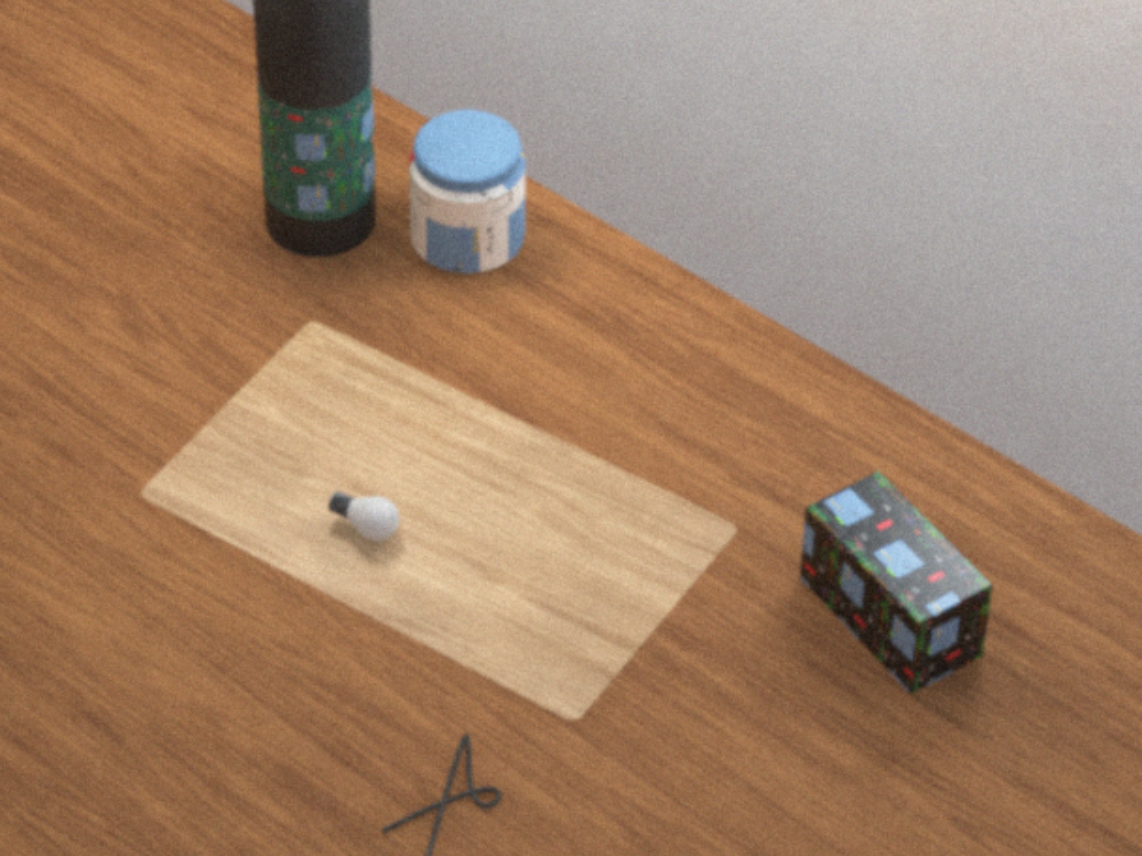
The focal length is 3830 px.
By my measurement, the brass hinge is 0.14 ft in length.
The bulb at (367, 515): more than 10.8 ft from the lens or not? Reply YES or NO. NO.
